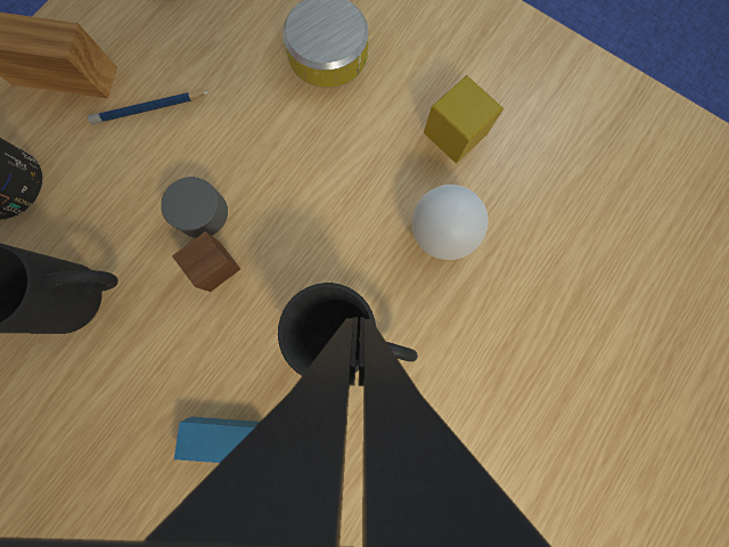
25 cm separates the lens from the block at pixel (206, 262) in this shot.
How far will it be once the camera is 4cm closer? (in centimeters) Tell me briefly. That comes to 21cm.
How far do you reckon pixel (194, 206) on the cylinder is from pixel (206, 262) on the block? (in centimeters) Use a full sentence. The segment joining pixel (194, 206) on the cylinder and pixel (206, 262) on the block has a length of 4.4cm.
